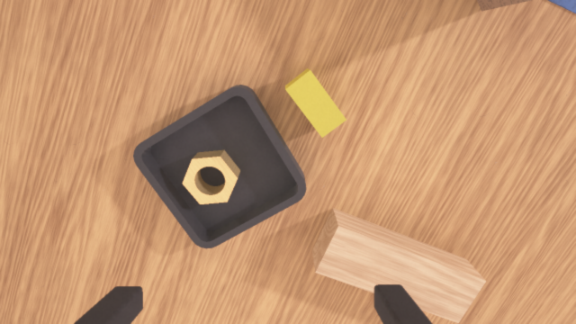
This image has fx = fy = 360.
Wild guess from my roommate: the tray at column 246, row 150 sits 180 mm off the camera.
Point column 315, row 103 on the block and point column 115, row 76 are 160 mm apart.
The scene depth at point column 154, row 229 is 321 mm.
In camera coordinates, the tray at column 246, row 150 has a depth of 298 mm.
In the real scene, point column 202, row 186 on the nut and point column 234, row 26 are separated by 130 mm, point to point.
